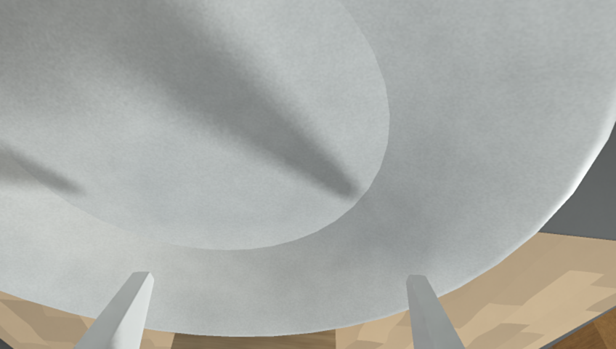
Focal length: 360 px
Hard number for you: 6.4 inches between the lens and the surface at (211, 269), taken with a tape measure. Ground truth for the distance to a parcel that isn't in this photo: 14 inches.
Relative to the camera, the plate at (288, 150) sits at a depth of 4.5 inches.
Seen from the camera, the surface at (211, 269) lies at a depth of 6.4 inches.
